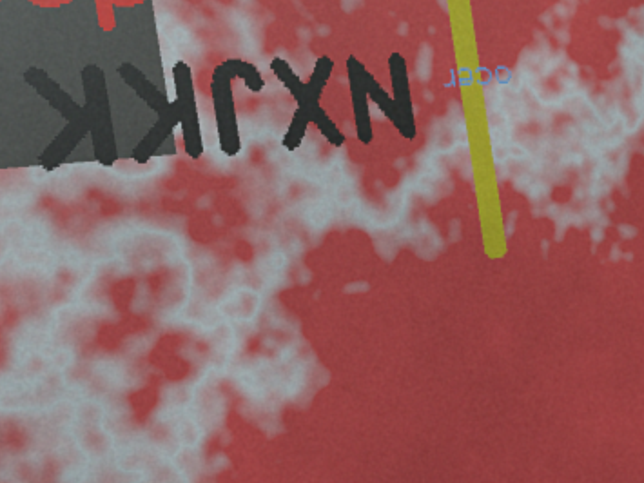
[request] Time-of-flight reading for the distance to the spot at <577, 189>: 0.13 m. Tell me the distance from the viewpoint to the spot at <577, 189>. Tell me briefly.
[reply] 0.13 m.
